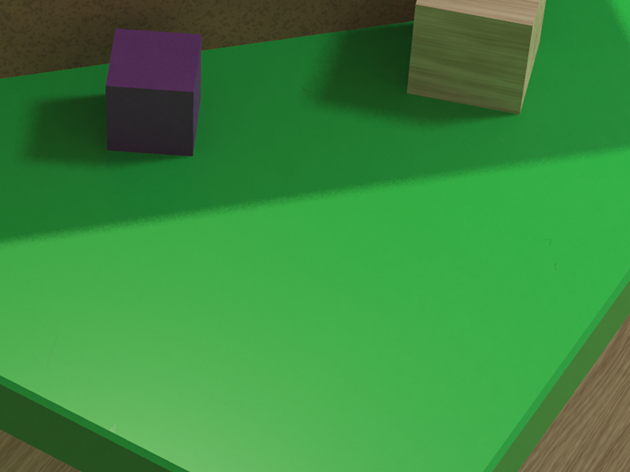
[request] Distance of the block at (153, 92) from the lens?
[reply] 34.4 inches
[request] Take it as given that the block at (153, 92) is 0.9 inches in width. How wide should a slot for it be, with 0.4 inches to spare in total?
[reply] 1.3 inches
